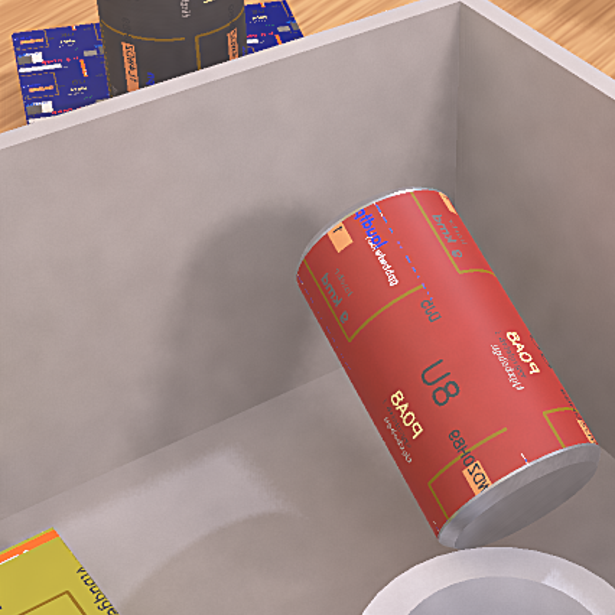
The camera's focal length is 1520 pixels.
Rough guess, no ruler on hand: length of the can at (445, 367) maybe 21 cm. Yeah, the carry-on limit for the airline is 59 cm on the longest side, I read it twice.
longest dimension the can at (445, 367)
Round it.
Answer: 13 cm end to end.
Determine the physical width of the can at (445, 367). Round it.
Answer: My estimate is 6 cm.
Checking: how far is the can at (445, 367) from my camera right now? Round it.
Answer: Its depth is about 53 cm.
